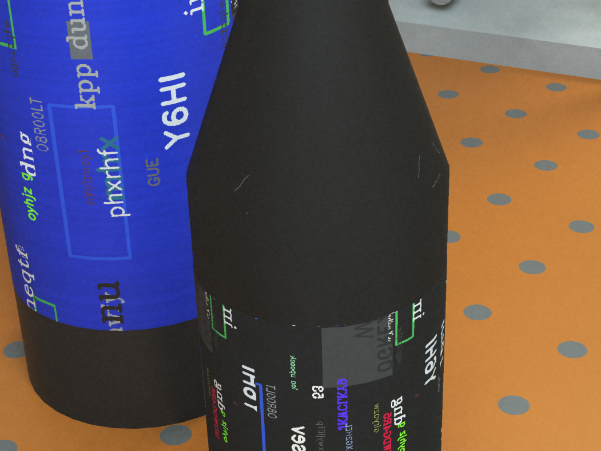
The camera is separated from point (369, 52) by 26 centimetres.
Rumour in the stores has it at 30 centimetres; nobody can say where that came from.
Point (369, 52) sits 26 centimetres from the camera.
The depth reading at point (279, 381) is 28 centimetres.
